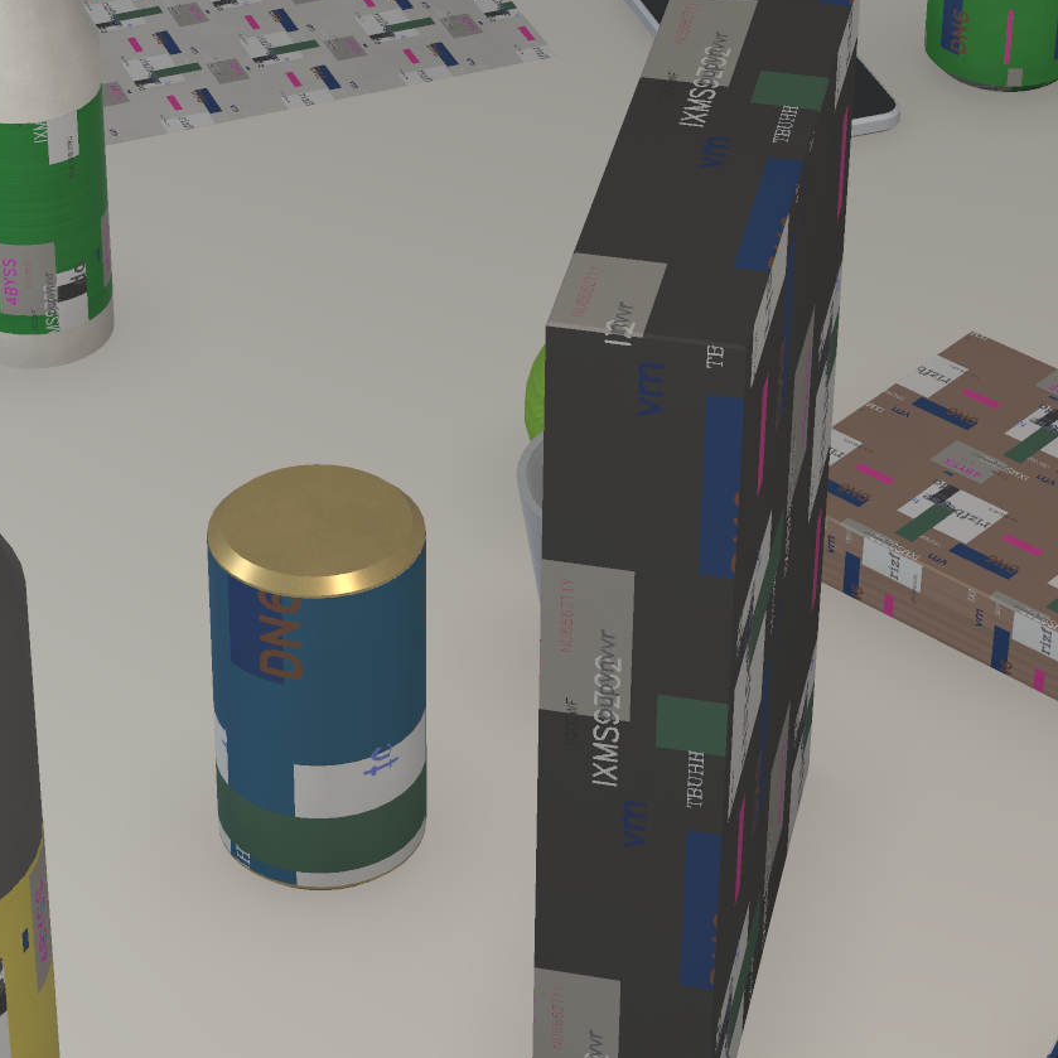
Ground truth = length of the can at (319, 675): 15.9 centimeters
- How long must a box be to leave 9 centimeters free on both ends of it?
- That comes to 33.9 centimeters.
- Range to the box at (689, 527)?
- Along the camera's viewing axis, the box at (689, 527) is 127.5 centimeters out.
